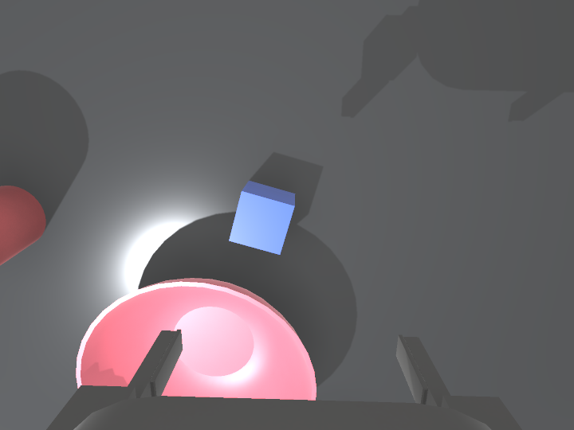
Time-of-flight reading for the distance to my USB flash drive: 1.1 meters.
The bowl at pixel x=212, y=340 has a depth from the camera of 0.288 meters.
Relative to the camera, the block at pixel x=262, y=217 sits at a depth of 0.225 meters.
